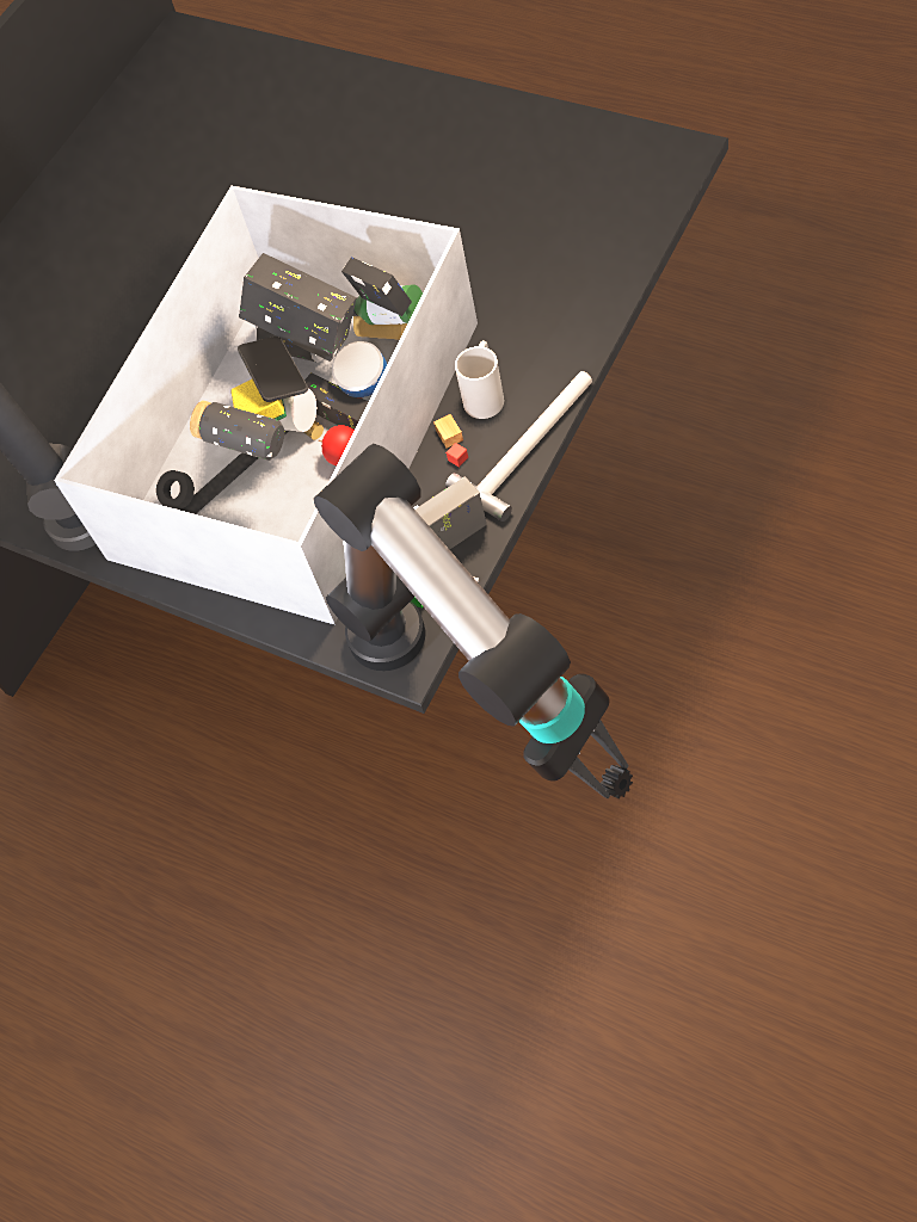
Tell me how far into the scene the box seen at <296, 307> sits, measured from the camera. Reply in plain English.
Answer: Approximately 7.3 ft.
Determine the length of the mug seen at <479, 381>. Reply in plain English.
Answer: 0.4 ft, roughly.
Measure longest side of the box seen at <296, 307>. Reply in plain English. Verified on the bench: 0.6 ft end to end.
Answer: It's 0.6 ft long.
